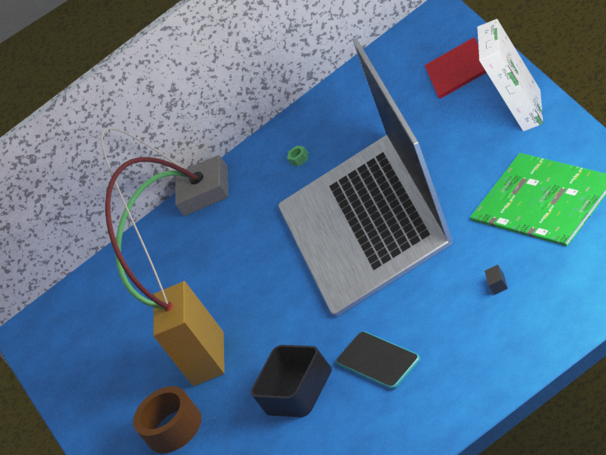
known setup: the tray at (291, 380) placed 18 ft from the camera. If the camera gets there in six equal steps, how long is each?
3 ft.
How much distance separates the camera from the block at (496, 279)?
17.6 ft.
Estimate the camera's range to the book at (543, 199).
18 ft.
